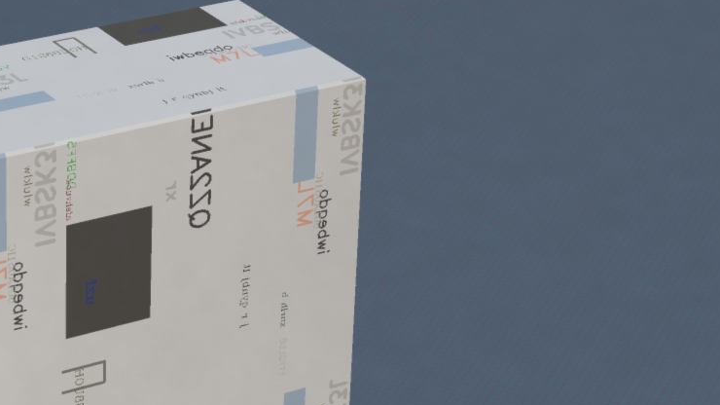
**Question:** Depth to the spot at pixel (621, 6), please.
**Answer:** 3.751 m

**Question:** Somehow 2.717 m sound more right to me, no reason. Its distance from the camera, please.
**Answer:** 3.751 m

